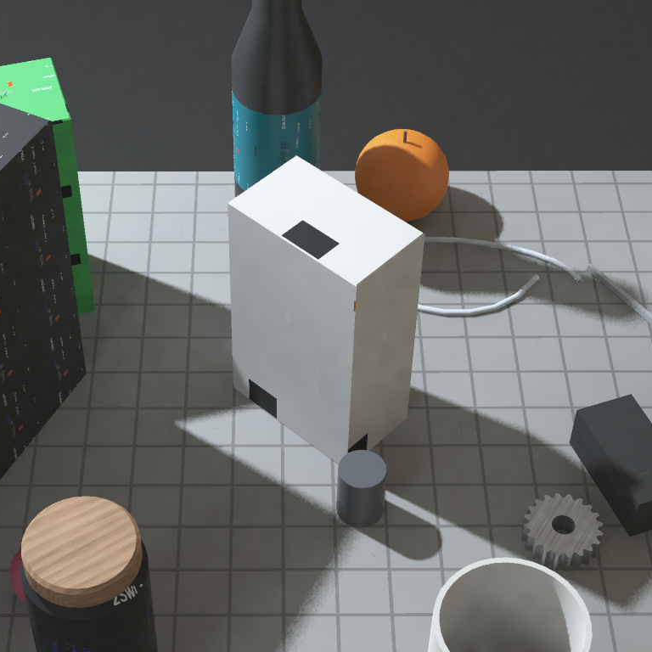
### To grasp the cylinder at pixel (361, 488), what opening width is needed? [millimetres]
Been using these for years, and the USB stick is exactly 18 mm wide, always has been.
28 mm

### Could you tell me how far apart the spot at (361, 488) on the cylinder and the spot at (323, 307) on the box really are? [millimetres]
110 mm

